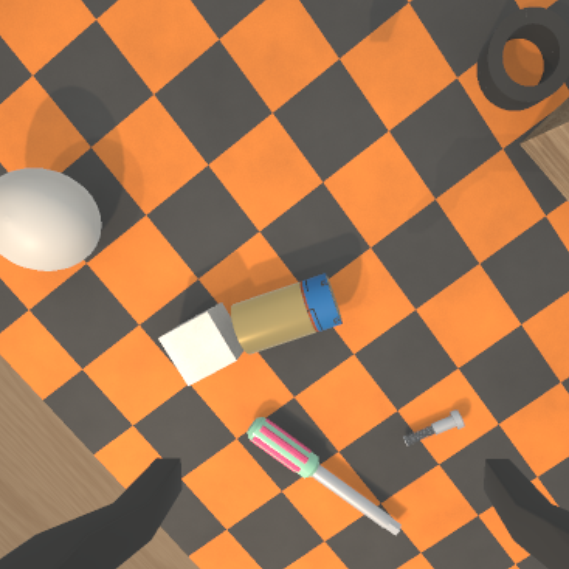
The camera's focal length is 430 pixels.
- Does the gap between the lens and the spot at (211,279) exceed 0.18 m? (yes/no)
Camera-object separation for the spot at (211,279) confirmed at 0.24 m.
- yes
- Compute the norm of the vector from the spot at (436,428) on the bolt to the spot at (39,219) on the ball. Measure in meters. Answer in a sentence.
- It comes to 0.22 m.
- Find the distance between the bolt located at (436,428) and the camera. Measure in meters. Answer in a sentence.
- That's 0.23 m.
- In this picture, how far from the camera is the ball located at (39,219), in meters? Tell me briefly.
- 0.2 m from the camera.
